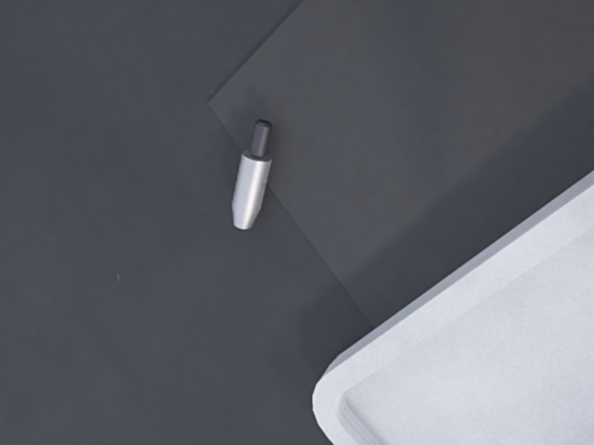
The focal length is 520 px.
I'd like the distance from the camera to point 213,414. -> About 21.3 centimeters
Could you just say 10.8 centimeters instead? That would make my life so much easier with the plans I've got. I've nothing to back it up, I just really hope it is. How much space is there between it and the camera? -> About 21.3 centimeters
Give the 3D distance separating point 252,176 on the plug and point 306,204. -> About 1.9 centimeters
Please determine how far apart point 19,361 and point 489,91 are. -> About 25.4 centimeters
